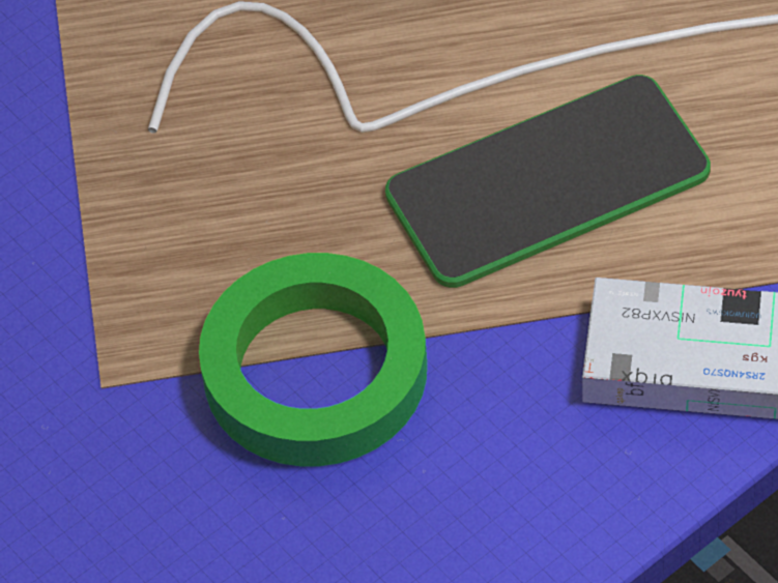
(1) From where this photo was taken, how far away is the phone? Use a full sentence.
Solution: The camera sees the phone at a depth of 1.71 m.
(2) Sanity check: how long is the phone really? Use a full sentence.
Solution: The overall length of the phone works out to 0.16 m.
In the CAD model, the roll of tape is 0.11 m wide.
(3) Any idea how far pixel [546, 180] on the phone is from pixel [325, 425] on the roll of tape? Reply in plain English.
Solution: Straight-line distance, pixel [546, 180] on the phone to pixel [325, 425] on the roll of tape: 0.19 m.
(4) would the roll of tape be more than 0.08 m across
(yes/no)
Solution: Yes
